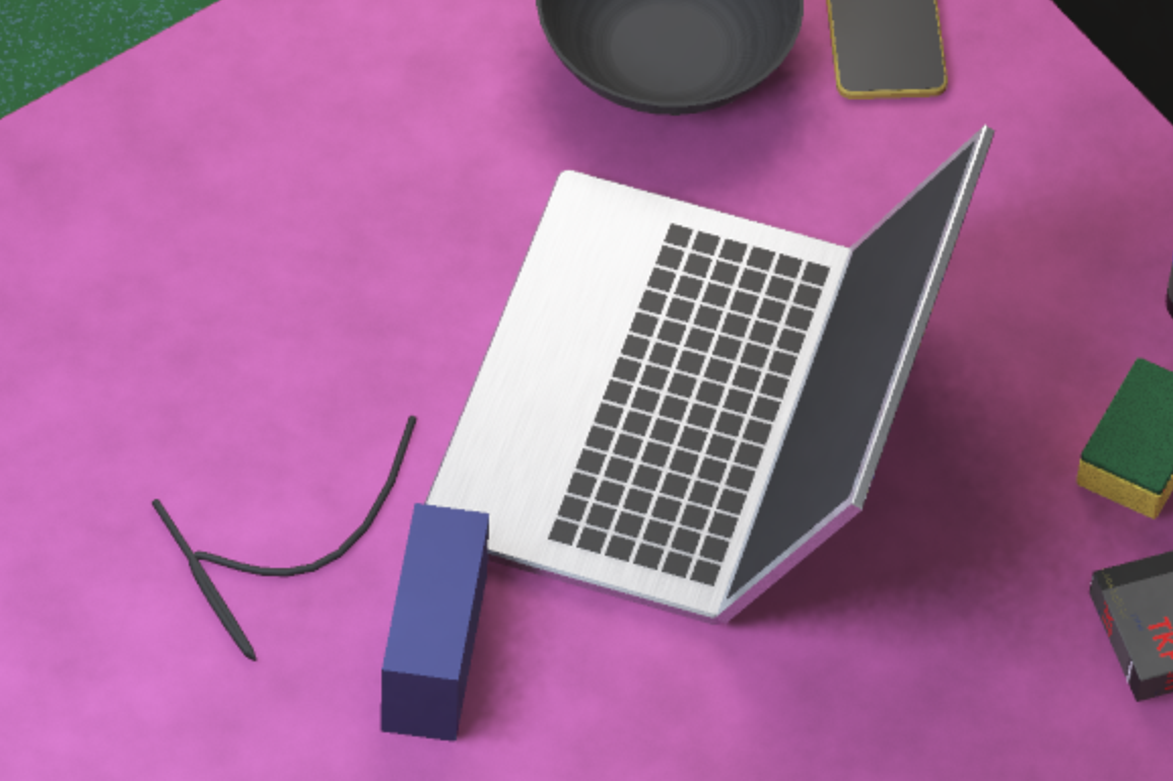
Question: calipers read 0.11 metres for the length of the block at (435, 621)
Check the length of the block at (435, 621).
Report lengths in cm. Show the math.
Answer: True size: about 11.0 cm, as given
There's nothing to calculate: the length is 11.0 cm.
